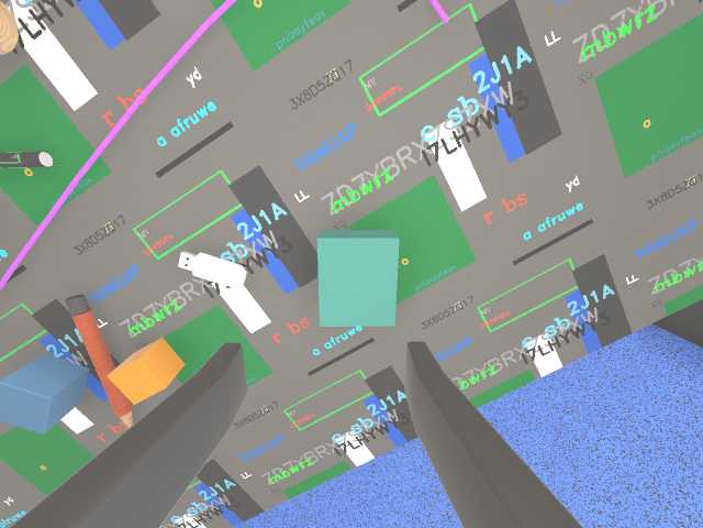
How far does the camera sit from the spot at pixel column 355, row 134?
That's 208 millimetres.
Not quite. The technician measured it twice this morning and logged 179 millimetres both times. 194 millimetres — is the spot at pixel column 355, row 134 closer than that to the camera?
Yes
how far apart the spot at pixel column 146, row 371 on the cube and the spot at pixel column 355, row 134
Straight line: 199 millimetres.
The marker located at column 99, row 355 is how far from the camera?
That's 206 millimetres.
